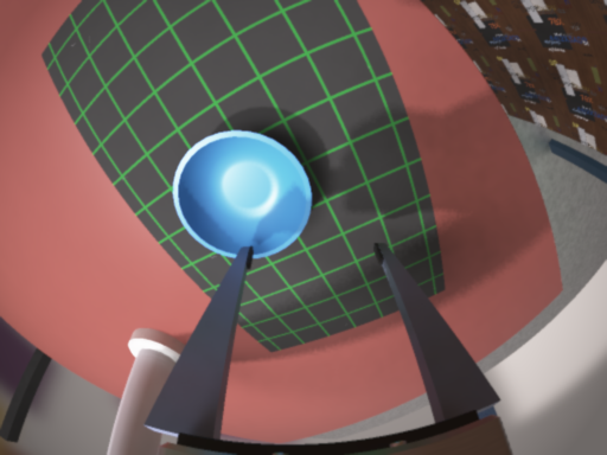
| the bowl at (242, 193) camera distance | 0.169 m |
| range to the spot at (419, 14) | 0.109 m |
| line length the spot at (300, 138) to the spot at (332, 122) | 0.023 m |
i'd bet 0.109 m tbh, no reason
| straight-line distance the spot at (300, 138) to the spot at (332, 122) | 0.023 m |
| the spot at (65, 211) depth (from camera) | 0.17 m |
